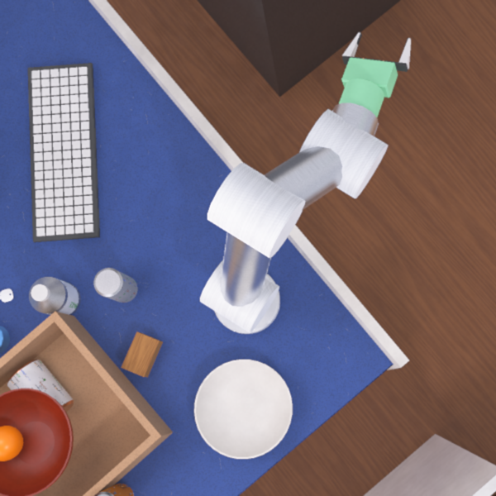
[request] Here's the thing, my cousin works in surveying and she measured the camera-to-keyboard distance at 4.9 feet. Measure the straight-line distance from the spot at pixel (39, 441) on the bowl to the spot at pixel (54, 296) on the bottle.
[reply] approximately 0.7 feet
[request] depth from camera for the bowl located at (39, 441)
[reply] approximately 4.5 feet
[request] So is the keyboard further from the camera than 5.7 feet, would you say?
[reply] no
